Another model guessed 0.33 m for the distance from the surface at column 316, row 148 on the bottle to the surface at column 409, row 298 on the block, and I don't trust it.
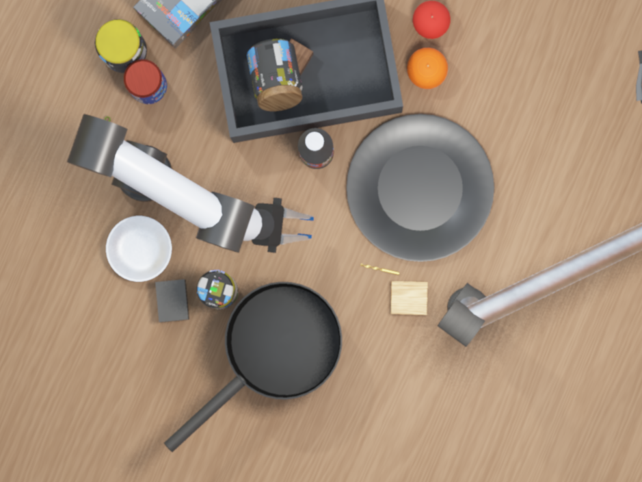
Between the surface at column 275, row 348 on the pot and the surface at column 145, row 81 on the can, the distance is 0.52 m.
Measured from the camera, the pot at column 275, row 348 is 4.5 m away.
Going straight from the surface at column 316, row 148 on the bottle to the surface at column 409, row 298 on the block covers 0.35 m.
